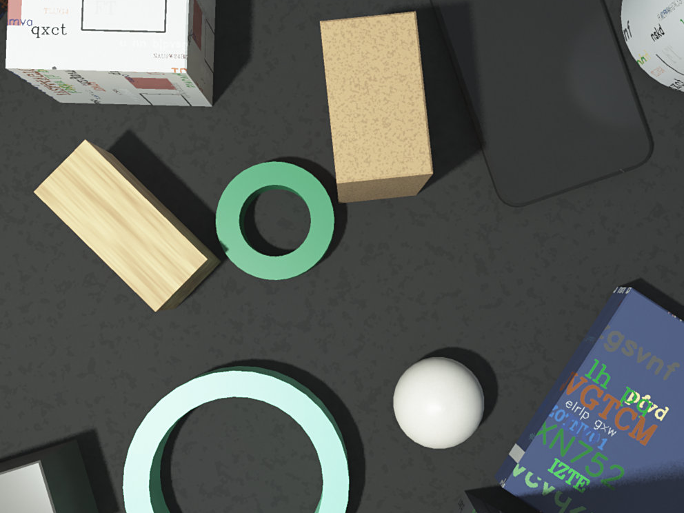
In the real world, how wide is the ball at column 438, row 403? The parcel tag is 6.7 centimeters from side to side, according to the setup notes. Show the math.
Distance ≈ 39.6 cm
Opposite edges: (394, 403), (483, 403)
Size in the image = 483 − 394 = 89 px
Focal length ≈ 920 px
Physical size = distance × size in the image / focal length = 39.6 × 89 / 920 = 3.8 cm
